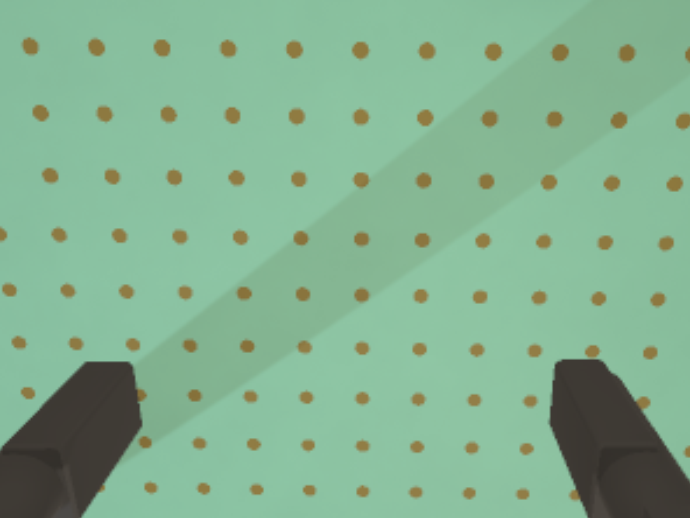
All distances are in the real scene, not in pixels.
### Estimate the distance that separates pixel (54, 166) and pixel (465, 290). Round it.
about 29 centimeters

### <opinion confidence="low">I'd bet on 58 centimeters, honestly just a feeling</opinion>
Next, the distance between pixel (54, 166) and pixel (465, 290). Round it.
about 29 centimeters

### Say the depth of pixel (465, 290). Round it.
about 35 centimeters

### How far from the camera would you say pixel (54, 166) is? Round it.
about 35 centimeters

